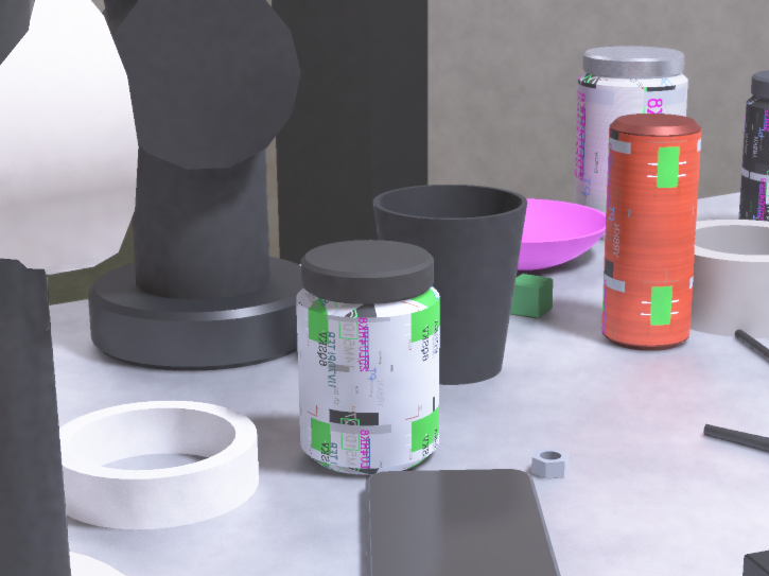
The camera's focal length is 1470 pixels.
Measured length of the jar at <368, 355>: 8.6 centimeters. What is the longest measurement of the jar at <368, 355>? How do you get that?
Physical size = 8.6 cm (your figure)
Answer: 8.6 cm
